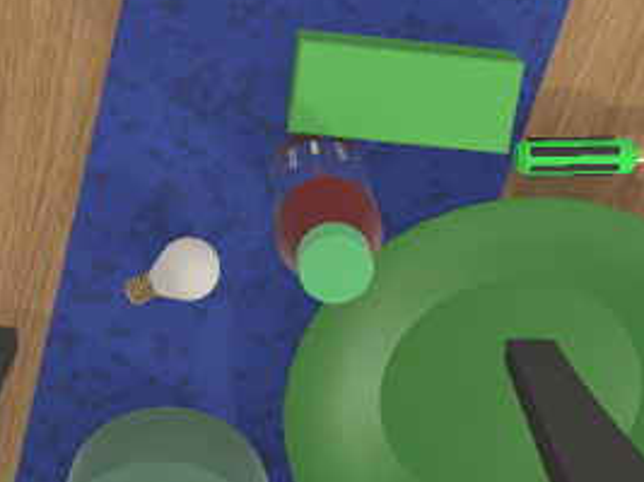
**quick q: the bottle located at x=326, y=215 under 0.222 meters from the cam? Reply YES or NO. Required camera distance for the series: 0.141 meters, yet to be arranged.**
NO

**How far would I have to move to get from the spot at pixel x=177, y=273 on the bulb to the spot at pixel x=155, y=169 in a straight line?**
About 0.054 meters

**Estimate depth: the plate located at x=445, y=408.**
About 0.565 meters

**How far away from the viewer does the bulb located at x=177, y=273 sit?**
About 0.491 meters

